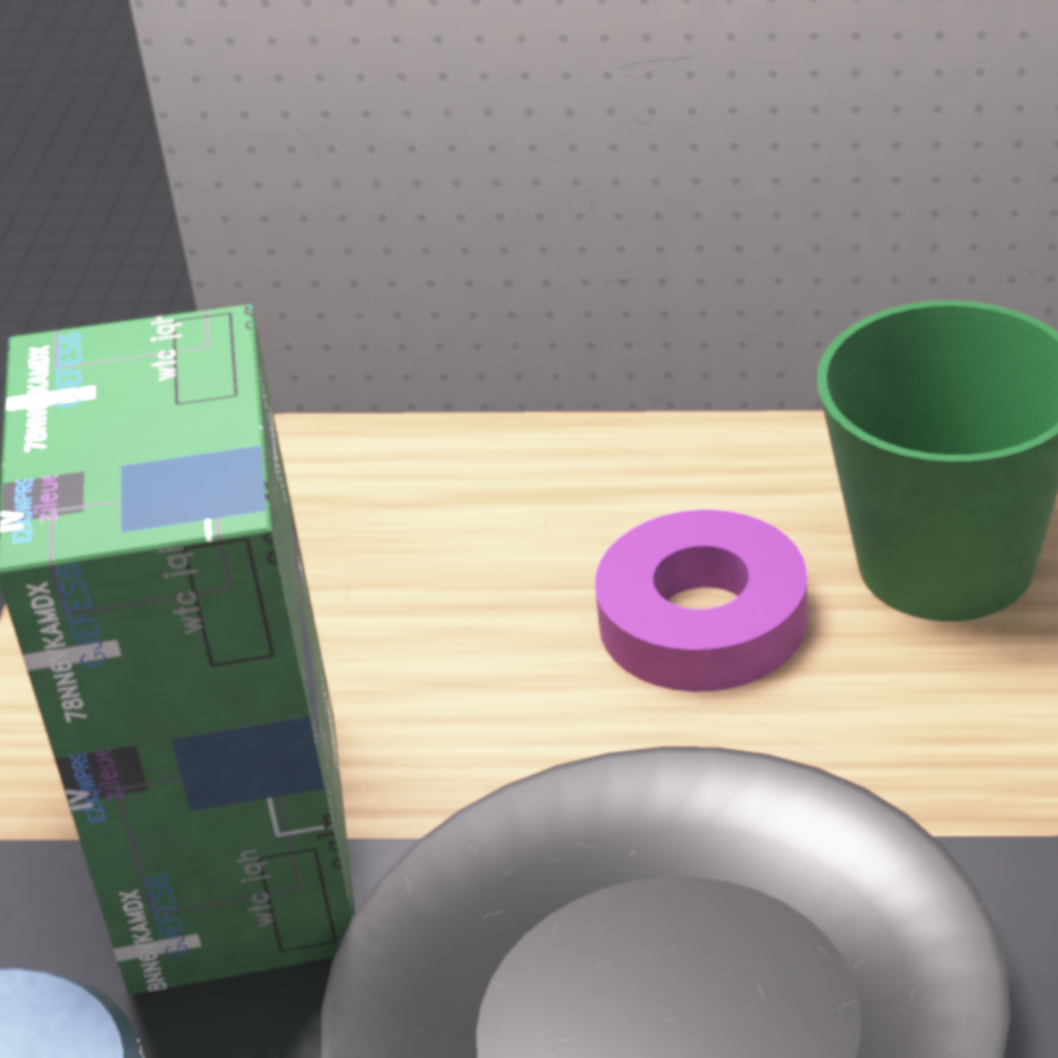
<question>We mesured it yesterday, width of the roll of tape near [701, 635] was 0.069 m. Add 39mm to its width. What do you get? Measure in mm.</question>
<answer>108mm</answer>
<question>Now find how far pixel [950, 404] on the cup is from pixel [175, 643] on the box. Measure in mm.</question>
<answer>About 310mm</answer>
